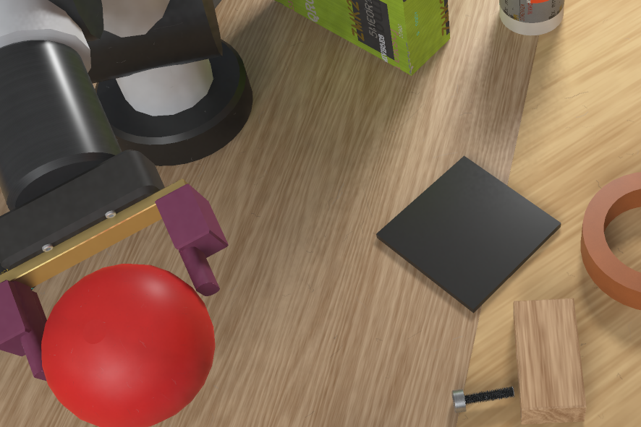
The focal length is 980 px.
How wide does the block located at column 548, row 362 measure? Around 4.2 cm across.
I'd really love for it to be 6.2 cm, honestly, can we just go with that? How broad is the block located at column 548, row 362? It measures about 4.2 cm.
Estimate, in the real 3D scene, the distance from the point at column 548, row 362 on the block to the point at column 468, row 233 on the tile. The distance is about 12.9 cm.
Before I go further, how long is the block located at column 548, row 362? 8.2 cm or so.
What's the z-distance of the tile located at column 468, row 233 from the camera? About 72.8 cm.
